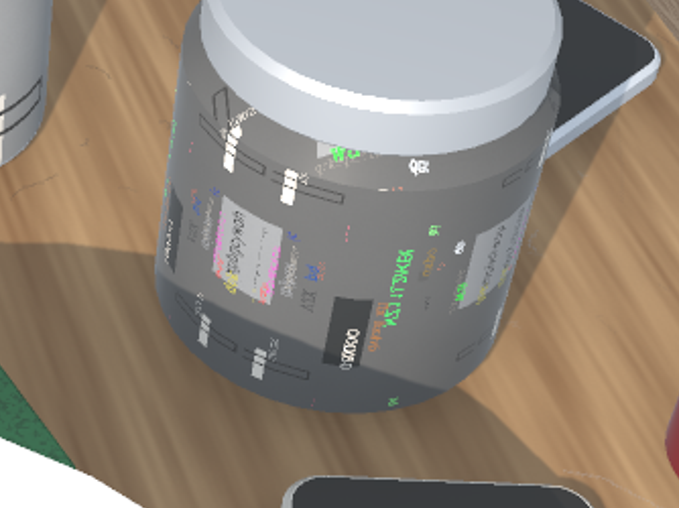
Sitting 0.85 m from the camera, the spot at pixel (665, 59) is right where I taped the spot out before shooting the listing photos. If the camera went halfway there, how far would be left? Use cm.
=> 42.5 centimetres
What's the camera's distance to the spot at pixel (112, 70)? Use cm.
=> Approx. 79.5 centimetres
